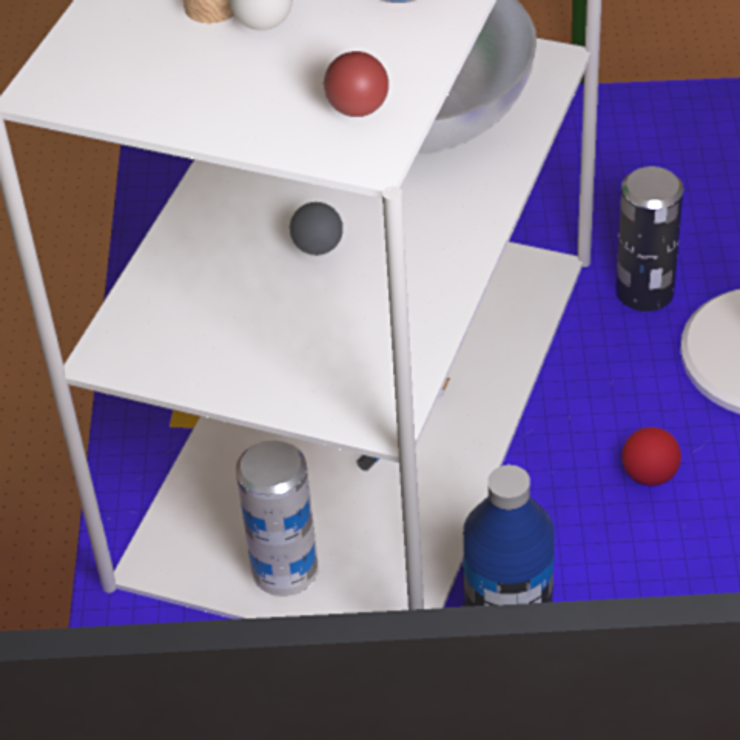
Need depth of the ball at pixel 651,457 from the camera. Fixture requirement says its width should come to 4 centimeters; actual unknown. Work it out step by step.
True size ~ 4.8 cm
Opposite edges: (622, 456), (680, 456)
Size in pixels = 680 - 622 = 58 px
Focal length ~ 1940 px
Distance from the camera = focal length * true size / size in pixels = 1940 * 4.8 / 58 = 160.6 cm
